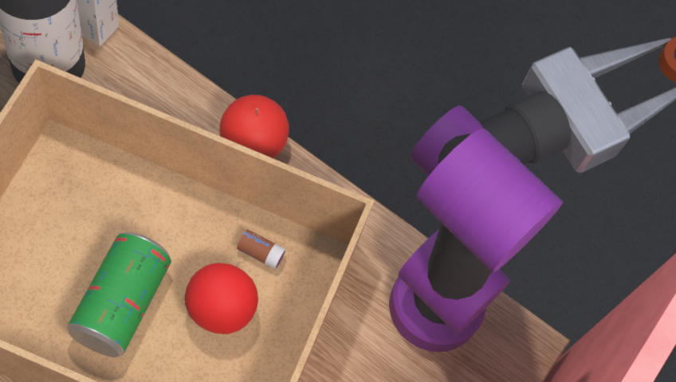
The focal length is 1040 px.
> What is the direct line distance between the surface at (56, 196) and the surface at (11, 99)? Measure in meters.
approximately 0.136 meters
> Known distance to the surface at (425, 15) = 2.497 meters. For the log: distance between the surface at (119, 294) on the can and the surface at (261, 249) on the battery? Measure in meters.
approximately 0.171 meters
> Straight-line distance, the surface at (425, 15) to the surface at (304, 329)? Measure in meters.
approximately 1.468 meters
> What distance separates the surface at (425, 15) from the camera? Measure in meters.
2.497 meters
